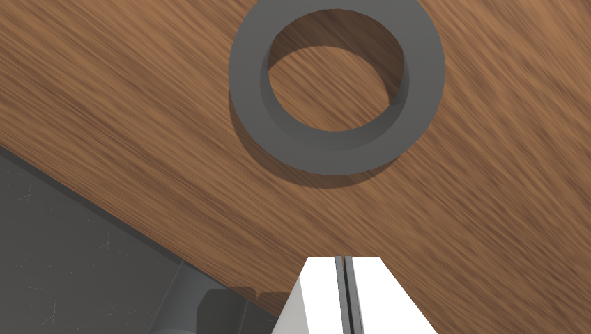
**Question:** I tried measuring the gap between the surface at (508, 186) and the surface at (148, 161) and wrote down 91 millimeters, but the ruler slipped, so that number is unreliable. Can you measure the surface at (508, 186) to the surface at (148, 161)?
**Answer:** 240 millimeters

